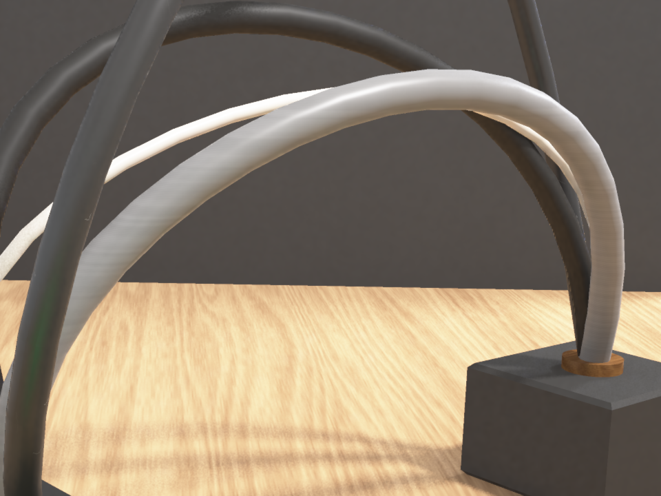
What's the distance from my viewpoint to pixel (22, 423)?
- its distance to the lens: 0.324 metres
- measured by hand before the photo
0.324 metres
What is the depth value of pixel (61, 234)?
0.309 metres
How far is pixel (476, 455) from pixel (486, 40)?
0.422 metres
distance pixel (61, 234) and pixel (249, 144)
0.075 metres
